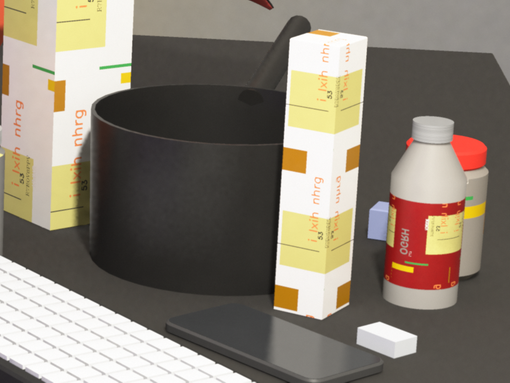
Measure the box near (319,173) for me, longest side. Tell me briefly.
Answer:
The true length of the box near (319,173), not its pixel size, is 0.7 feet.
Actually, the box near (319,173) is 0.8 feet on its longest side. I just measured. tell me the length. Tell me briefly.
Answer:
The longest visible dimension of the box near (319,173) is 0.8 feet.
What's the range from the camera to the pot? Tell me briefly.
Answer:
The camera sees the pot at a depth of 6.1 feet.
